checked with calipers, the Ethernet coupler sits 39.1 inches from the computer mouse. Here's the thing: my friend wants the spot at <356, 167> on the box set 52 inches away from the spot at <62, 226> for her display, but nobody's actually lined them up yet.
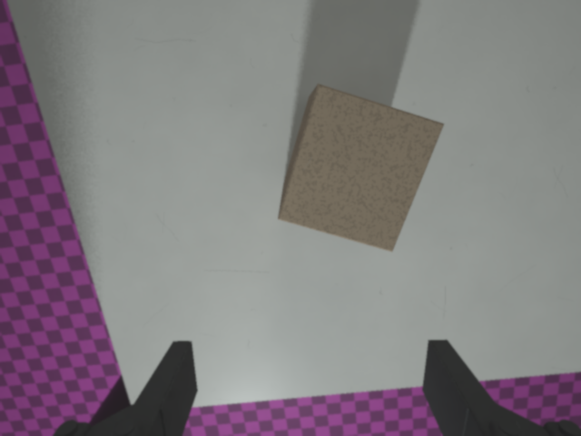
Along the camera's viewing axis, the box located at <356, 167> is 6.2 inches out.
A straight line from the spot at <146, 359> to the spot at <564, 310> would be 13.9 inches long.
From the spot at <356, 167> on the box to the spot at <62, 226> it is 41.1 inches.
